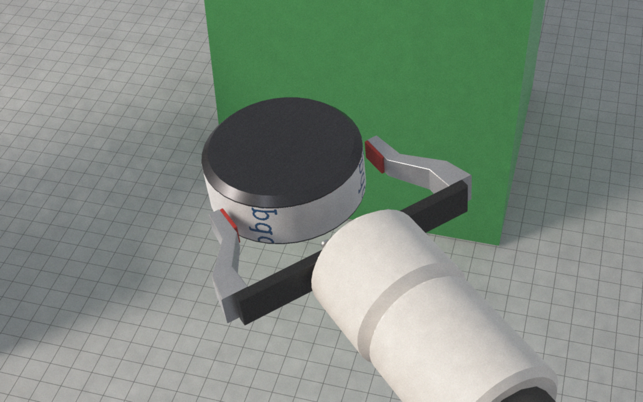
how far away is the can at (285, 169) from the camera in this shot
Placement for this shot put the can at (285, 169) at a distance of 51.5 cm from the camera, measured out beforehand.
51.5 cm.
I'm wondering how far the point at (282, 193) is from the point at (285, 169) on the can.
1.7 cm.
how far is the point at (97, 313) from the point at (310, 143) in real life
101.2 cm.
